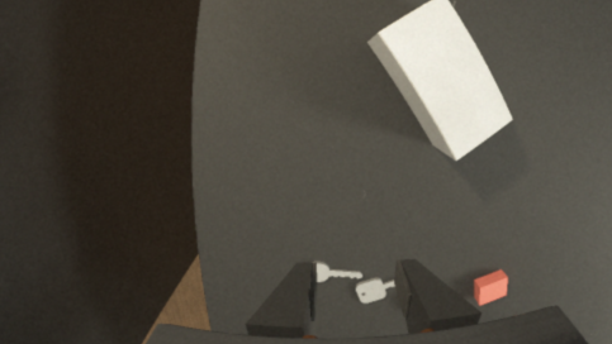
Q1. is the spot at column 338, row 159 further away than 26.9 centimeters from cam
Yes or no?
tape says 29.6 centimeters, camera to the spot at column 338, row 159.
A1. yes

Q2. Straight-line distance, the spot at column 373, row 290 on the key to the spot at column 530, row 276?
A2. 24.1 centimeters

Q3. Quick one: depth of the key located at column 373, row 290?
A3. It's 33.8 centimeters away.

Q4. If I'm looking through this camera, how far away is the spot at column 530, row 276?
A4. That's 33 centimeters.

